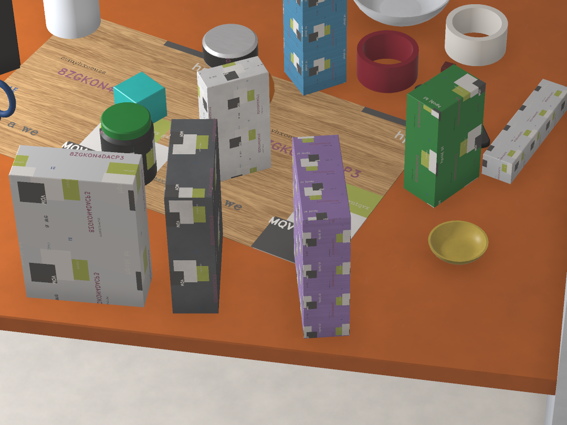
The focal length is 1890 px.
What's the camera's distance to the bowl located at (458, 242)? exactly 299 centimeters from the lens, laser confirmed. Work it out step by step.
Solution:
Depth = 299.0 cm, as given
So the depth is 299.0 cm.
